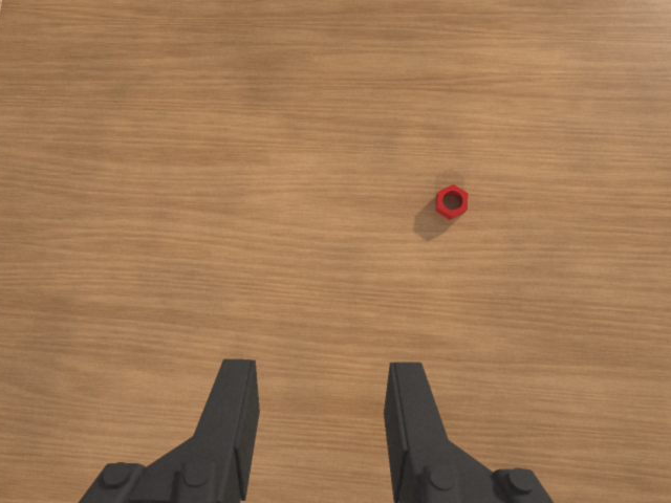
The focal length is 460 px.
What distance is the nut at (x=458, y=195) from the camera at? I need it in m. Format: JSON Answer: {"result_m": 0.205}
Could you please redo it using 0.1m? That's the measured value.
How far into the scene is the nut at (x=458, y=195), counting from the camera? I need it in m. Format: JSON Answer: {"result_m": 0.1}
